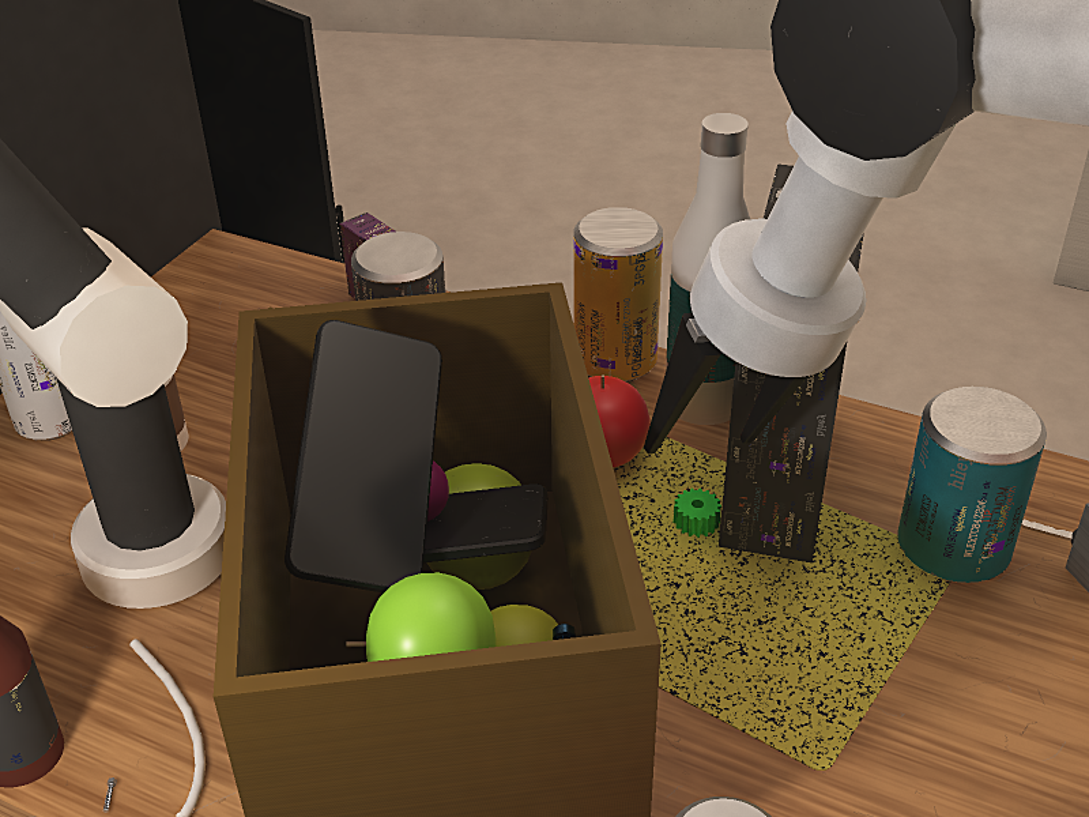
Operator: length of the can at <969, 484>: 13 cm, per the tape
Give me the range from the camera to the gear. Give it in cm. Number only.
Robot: 92.7
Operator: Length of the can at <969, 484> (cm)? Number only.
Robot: 13
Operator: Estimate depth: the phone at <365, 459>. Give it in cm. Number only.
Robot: 76.7
